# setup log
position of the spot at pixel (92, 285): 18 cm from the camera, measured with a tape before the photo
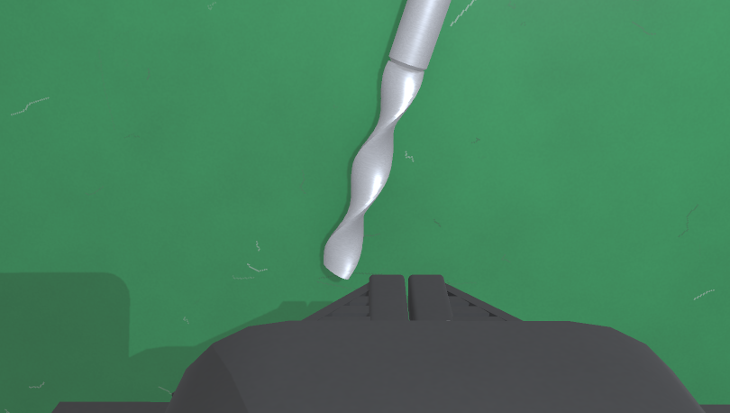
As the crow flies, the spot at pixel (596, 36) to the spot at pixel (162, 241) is 11.8 cm.
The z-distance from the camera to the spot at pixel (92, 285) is 18 cm.
